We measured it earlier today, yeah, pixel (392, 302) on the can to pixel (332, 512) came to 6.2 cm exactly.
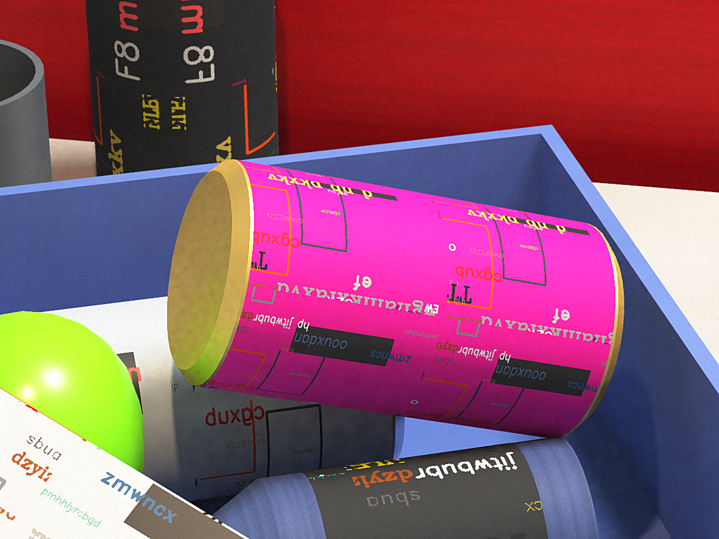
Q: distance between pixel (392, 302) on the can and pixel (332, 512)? 6.2 cm
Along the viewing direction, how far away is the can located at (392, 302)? 69 cm
